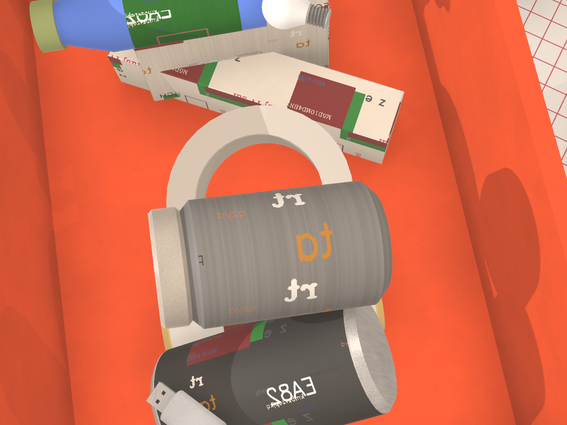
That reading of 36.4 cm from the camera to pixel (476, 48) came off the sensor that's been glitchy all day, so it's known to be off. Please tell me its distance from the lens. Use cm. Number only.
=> 45.2
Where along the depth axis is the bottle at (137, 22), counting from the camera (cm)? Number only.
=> 46.2
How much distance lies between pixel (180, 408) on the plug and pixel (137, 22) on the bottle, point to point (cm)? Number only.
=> 21.7
